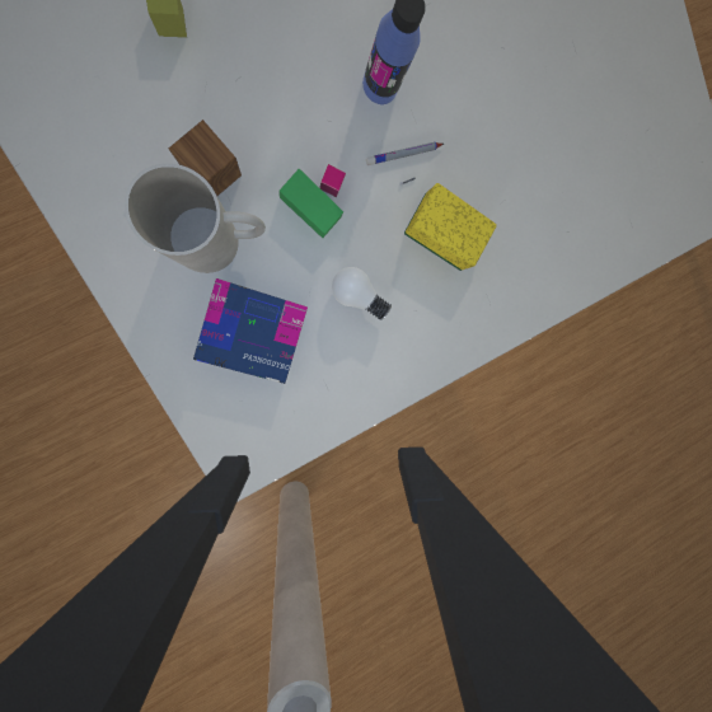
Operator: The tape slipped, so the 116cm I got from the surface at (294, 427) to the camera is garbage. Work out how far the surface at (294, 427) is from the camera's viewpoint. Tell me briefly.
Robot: The distance from the camera to the surface at (294, 427) is 46cm.
